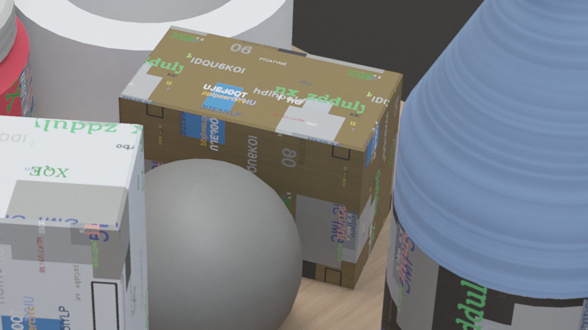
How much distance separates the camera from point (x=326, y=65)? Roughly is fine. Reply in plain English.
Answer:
I'd estimate 57 centimeters.
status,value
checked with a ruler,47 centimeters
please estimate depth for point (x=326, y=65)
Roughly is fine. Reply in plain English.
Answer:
The depth is 47 centimeters.
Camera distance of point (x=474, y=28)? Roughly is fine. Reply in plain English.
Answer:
It's 31 centimeters away.
